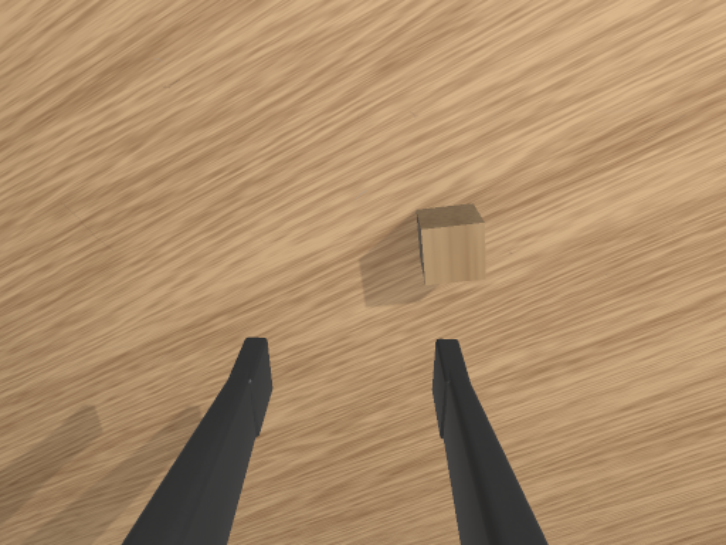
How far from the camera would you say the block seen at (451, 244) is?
223 mm.

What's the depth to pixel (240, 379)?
123 mm.

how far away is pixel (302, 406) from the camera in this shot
306 mm.

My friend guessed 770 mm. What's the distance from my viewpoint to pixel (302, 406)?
306 mm.

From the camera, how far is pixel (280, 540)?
365 mm.

